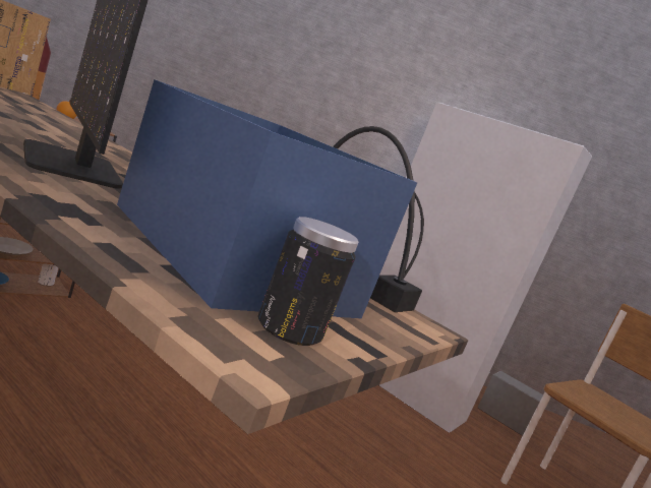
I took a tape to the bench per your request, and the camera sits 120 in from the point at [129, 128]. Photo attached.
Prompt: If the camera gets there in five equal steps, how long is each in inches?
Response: 24 in

